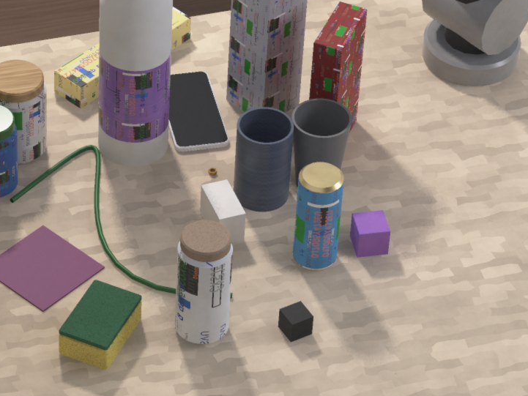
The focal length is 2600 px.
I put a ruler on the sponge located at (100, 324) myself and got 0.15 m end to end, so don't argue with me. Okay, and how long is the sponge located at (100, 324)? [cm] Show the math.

Physical size ≈ 15.0 cm, as given
Answer: 15.0 cm
